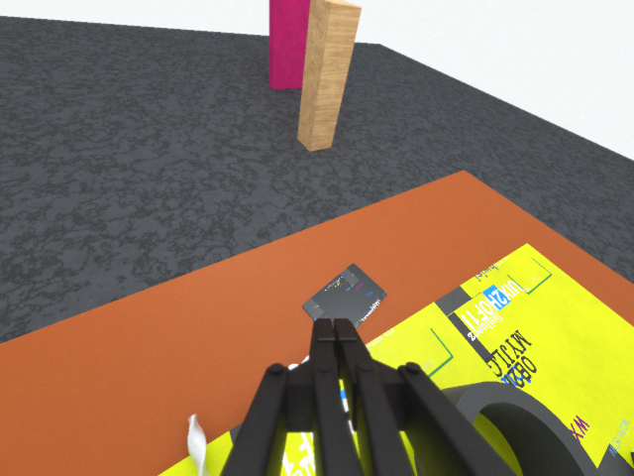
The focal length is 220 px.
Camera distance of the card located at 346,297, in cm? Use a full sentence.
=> The card located at 346,297 sits 24 cm from the camera.
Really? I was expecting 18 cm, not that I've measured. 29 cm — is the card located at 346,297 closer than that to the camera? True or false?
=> True
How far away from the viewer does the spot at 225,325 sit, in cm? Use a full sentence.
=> The spot at 225,325 is at a depth of 21 cm.
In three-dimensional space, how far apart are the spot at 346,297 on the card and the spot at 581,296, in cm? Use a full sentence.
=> Between the spot at 346,297 on the card and the spot at 581,296, the distance is 33 cm.
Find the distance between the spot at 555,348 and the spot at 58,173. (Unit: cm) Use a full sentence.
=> As the crow flies, the spot at 555,348 to the spot at 58,173 is 182 cm.
